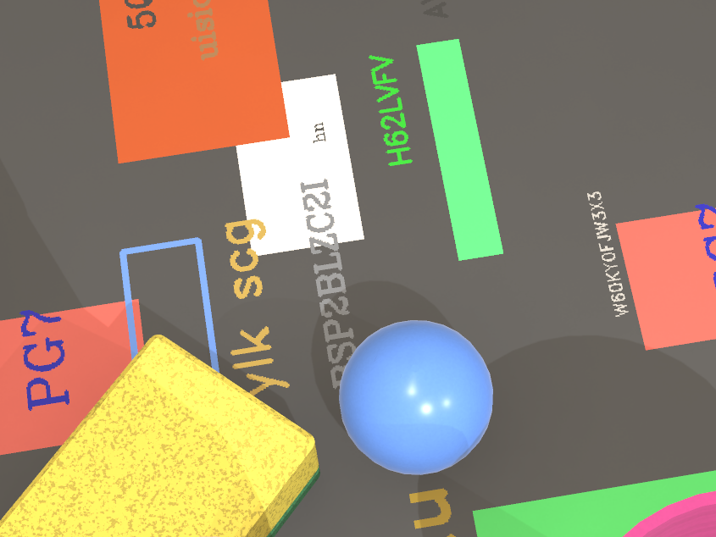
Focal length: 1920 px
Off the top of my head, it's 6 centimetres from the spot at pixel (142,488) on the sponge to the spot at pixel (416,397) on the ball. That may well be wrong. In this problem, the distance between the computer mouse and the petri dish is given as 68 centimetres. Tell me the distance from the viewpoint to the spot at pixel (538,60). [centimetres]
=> About 60 centimetres
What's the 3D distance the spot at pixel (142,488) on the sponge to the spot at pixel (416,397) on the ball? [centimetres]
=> About 8 centimetres
